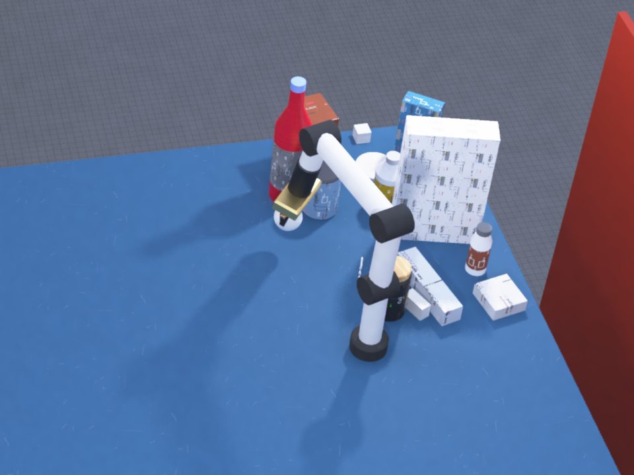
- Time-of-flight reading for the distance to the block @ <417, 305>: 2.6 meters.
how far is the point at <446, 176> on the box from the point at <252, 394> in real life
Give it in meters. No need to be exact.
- 0.5 meters
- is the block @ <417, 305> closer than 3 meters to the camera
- yep
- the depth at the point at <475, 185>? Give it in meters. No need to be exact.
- 2.7 meters
